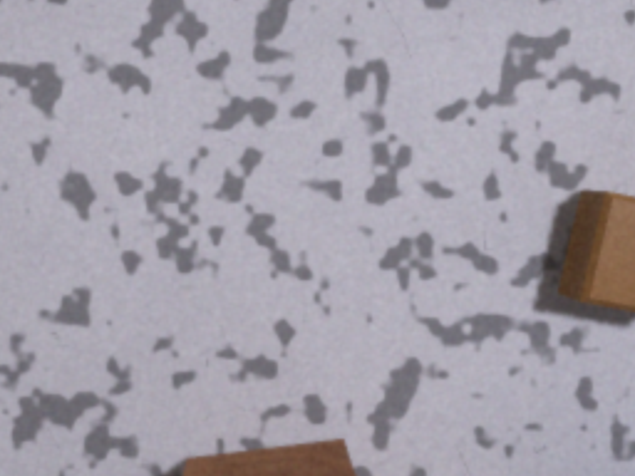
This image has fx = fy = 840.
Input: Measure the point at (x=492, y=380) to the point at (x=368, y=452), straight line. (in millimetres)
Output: About 36 millimeters.
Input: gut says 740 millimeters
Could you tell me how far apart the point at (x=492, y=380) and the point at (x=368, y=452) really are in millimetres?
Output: About 36 millimeters.
